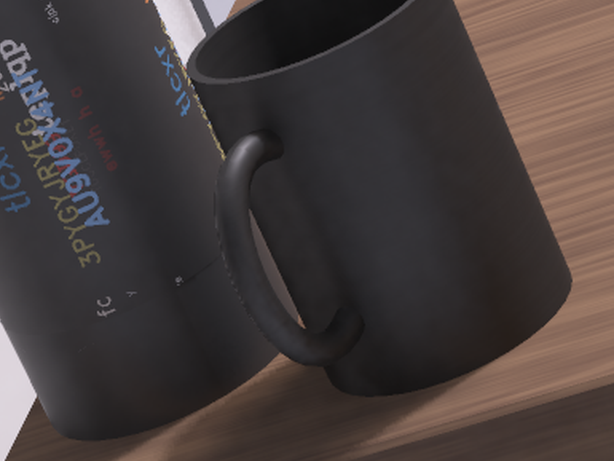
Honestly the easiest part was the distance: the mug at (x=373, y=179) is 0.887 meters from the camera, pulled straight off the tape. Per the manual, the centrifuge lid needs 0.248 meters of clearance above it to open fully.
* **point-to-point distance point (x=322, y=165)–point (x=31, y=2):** 0.089 meters
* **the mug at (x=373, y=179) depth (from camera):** 0.887 meters
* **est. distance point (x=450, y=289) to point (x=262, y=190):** 0.053 meters
